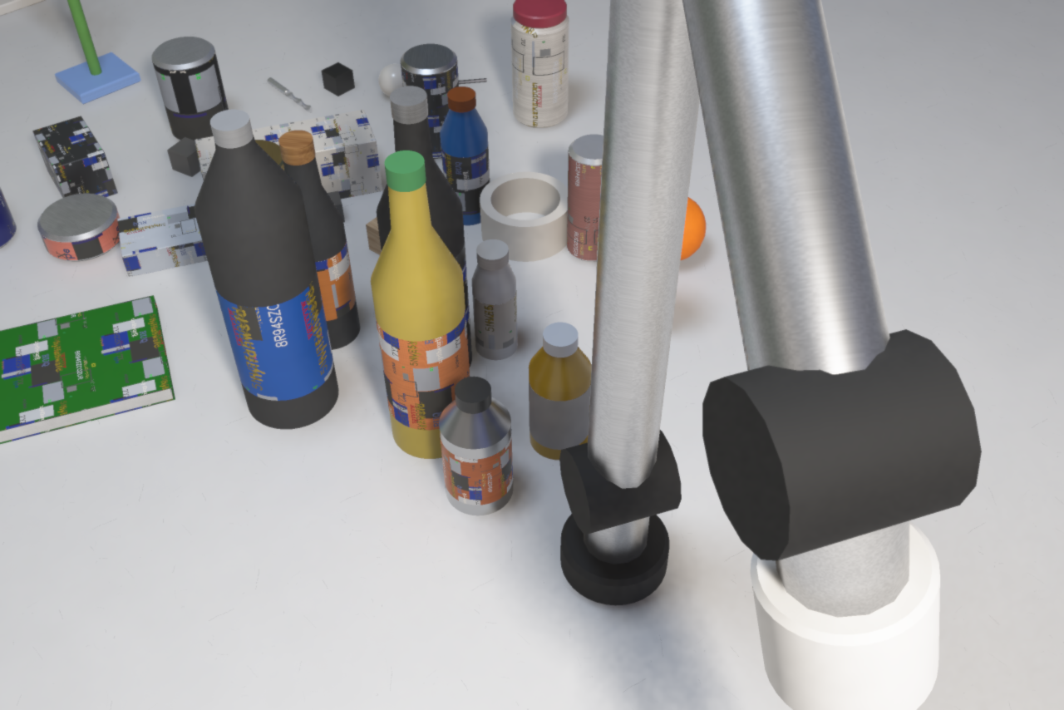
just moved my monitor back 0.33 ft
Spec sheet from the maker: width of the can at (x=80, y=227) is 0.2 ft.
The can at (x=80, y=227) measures 0.2 ft across.
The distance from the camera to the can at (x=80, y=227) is 3 ft.
